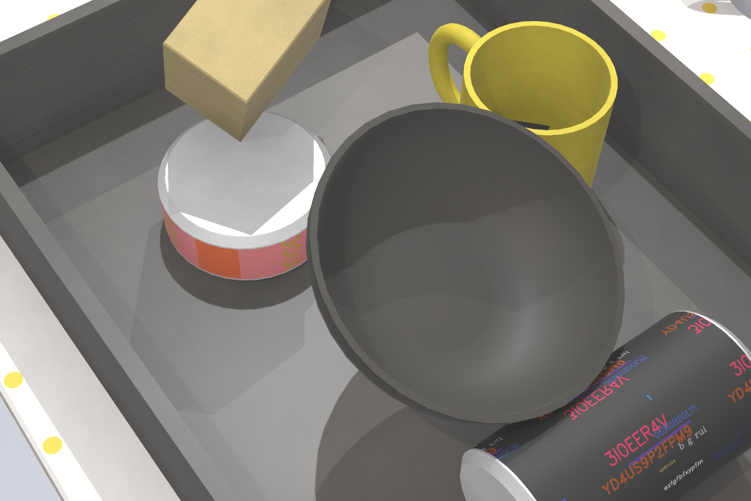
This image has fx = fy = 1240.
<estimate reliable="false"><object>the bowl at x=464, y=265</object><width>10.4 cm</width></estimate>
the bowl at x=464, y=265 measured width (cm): 13.9
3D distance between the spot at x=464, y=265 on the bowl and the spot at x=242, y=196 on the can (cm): 11.5
